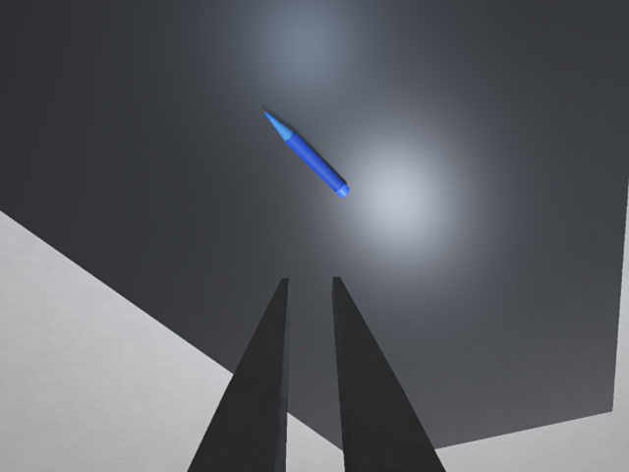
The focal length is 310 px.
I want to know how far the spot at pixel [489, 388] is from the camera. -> 602 mm
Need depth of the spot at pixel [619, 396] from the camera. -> 1988 mm
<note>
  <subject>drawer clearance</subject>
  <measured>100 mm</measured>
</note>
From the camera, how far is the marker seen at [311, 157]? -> 292 mm
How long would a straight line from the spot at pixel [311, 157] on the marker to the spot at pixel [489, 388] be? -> 590 mm
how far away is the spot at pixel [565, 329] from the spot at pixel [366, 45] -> 522 mm
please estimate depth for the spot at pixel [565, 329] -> 490 mm
